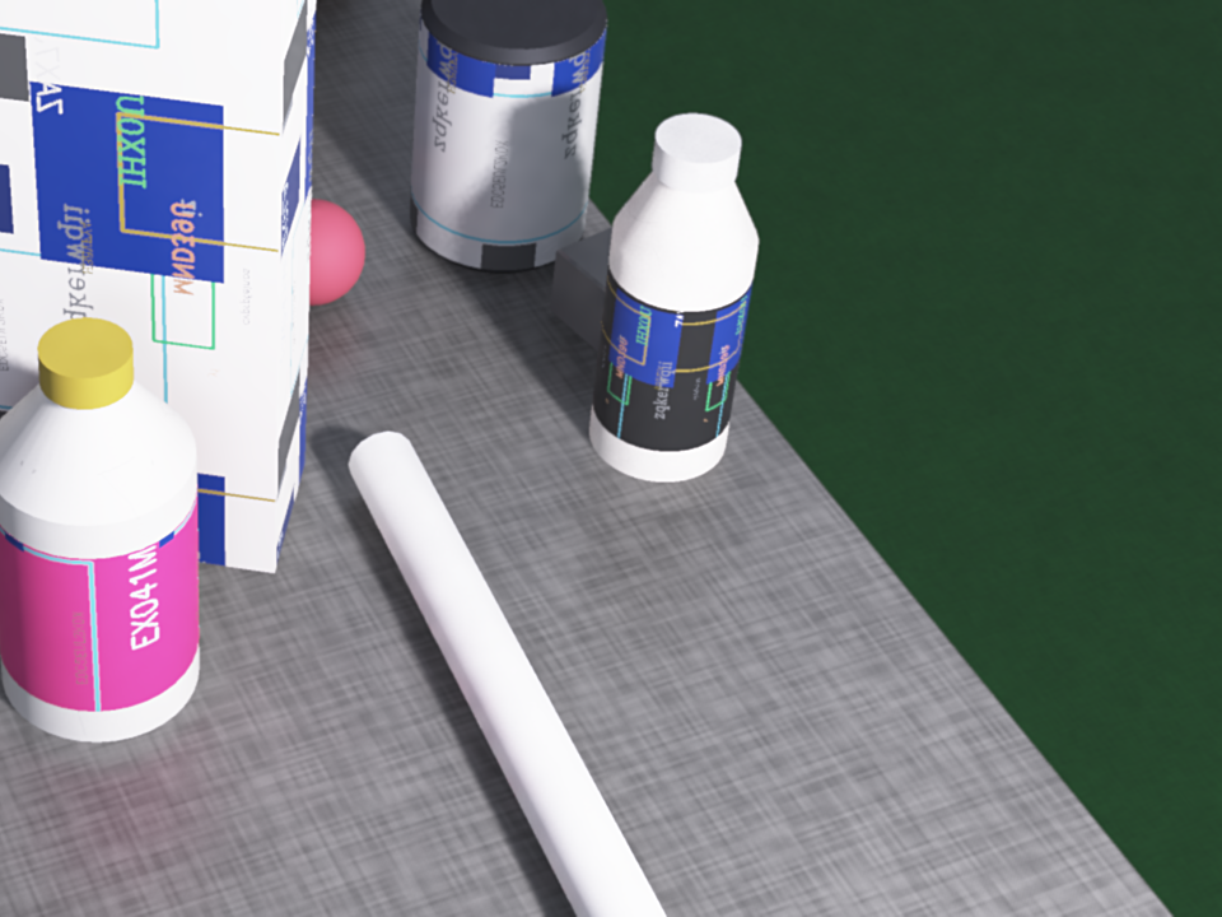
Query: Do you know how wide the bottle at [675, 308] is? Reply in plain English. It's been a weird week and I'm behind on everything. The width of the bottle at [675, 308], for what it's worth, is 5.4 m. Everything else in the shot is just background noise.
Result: About 0.052 m, going by the photo. Is 5.4 m a typo?
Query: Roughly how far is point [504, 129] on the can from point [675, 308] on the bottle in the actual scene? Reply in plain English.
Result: Around 0.133 m.
